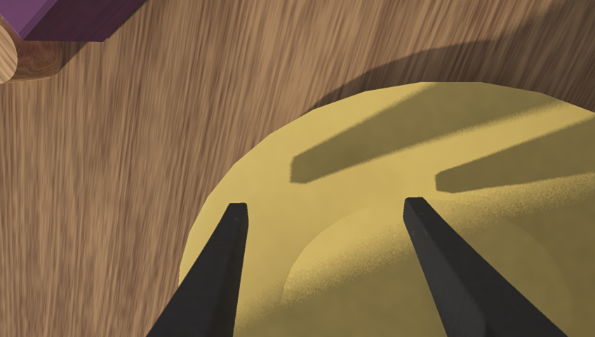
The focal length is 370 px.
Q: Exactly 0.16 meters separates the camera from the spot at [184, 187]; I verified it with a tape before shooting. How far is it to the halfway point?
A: That comes to 0.08 meters.
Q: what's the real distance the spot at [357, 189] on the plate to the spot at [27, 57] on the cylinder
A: Straight line: 0.13 meters.
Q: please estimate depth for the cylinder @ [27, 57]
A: 0.134 meters from the camera.
